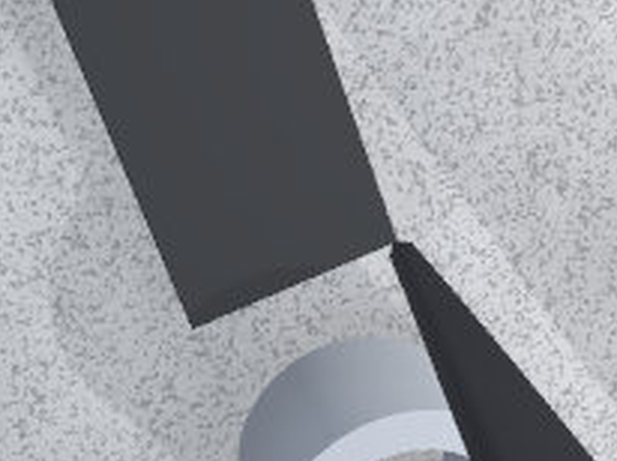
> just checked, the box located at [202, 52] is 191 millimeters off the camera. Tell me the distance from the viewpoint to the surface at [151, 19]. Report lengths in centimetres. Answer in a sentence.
That's 18.2 centimeters.
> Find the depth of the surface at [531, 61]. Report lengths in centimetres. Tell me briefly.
Depth: 25.9 centimeters.
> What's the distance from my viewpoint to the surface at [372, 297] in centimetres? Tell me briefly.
Depth: 27 centimeters.
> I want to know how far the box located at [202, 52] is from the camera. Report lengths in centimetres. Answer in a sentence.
The stated value is 19.1 centimeters.
